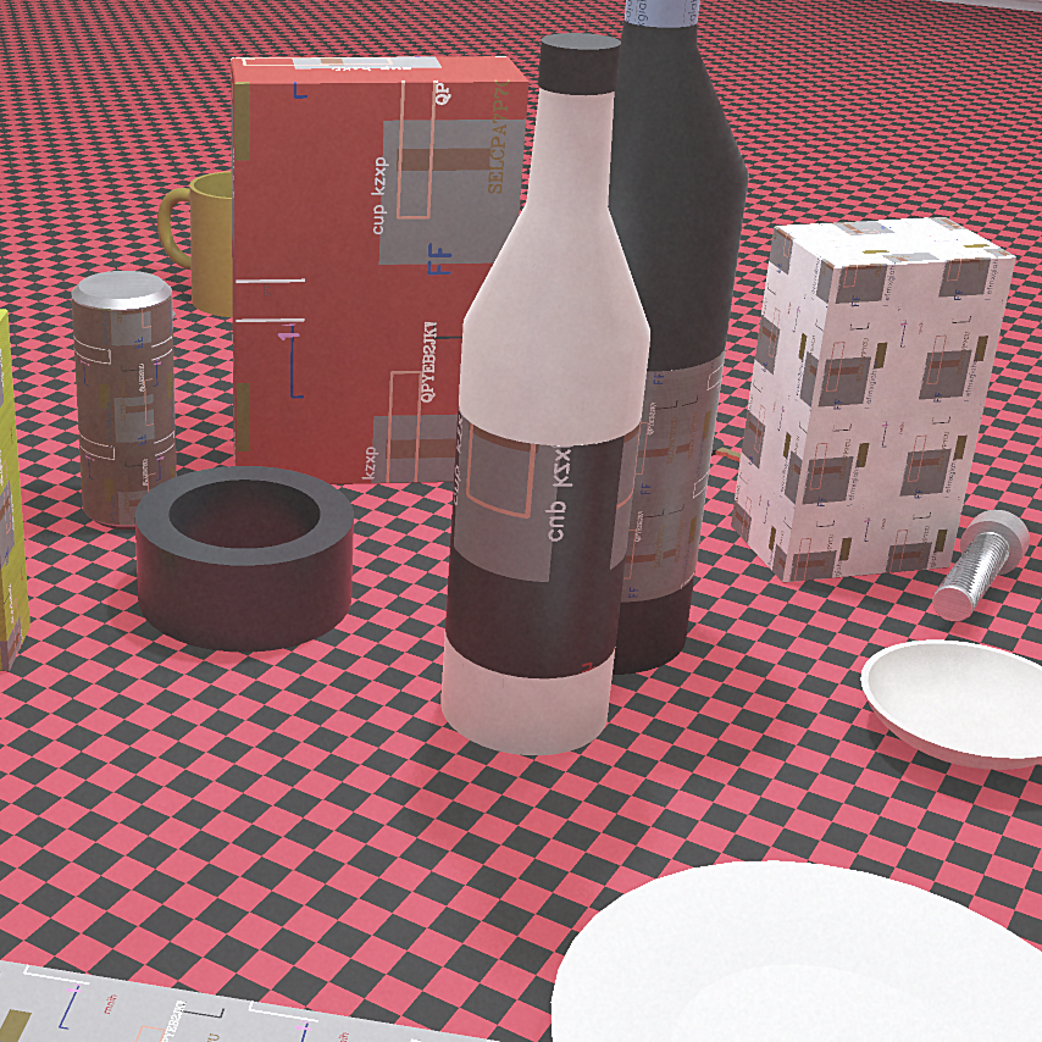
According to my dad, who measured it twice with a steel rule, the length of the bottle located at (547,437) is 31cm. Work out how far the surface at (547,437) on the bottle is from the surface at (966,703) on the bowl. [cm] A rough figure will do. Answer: 26cm.
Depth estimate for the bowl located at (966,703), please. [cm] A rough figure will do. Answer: 79cm.
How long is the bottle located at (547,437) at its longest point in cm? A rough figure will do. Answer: 31cm.
